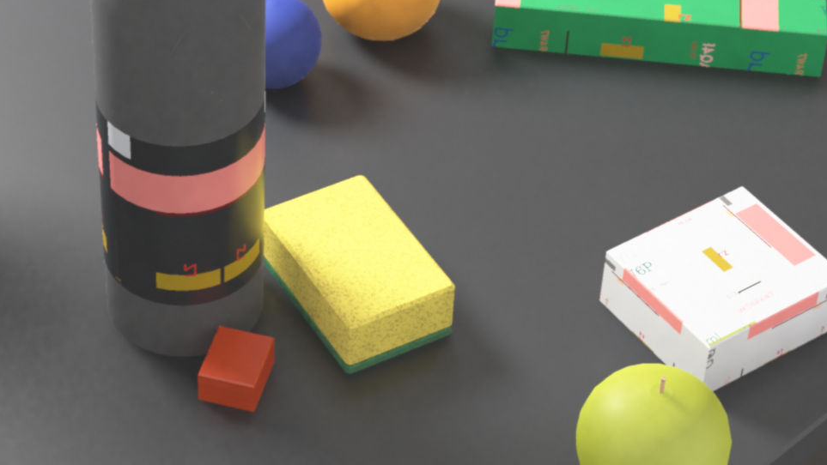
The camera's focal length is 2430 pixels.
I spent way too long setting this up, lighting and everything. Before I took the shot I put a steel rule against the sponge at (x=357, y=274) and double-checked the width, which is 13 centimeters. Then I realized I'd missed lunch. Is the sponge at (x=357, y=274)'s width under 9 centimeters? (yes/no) No
